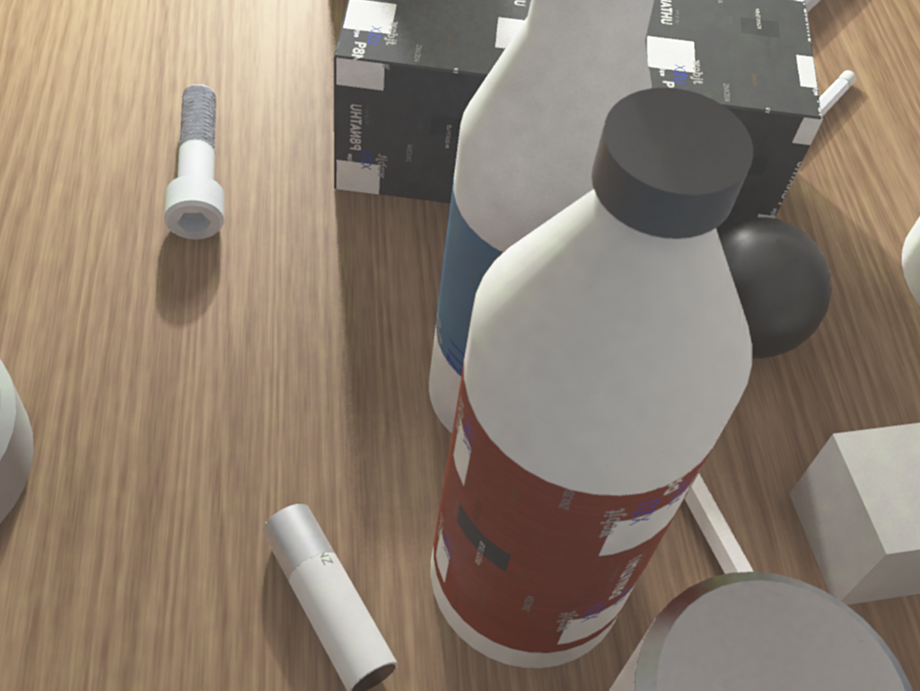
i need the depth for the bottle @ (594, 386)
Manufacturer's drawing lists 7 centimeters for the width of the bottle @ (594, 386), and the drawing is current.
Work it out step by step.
True size = 7.0 cm (as stated)
Edges: (473, 307), (715, 442)
Size in pixels = sqrt((715 - 473)^2 + (442 - 307)^2) = 277 px
Focal length: about 1090 px
Depth = focal length * true size / size in pixels = 1090 * 7.0 / 277 = 27.5 cm
